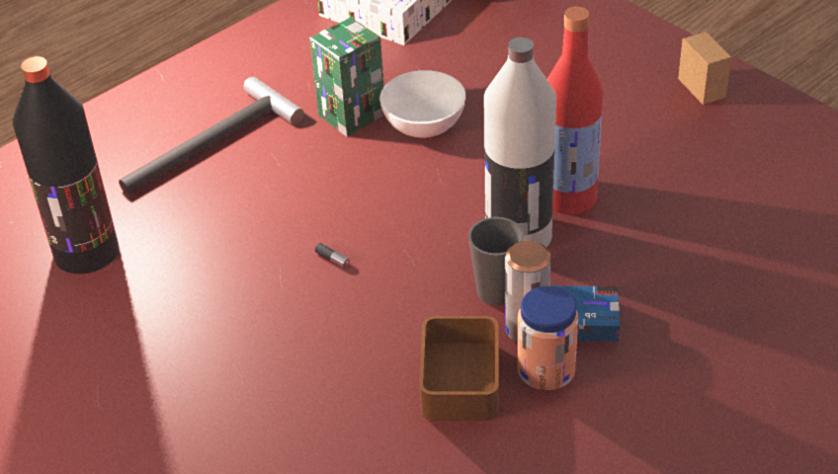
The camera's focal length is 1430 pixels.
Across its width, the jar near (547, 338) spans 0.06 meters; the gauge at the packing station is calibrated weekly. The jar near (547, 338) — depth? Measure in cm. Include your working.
Actual size: about 6.0 cm, as given
Edge pixels: (518, 338), (576, 338)
Size in pixels = 576 - 518 = 58 px
Distance = focal length * actual size / size in pixels = 1430 * 6.0 / 58 = 147.9 cm
